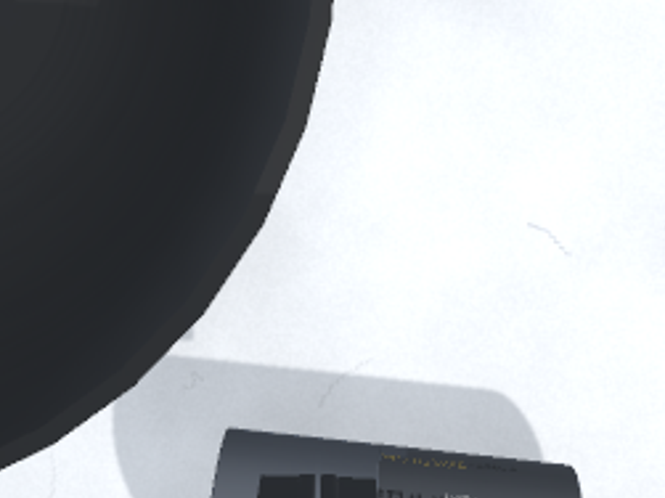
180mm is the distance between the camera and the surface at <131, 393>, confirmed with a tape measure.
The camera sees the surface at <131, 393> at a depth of 180mm.
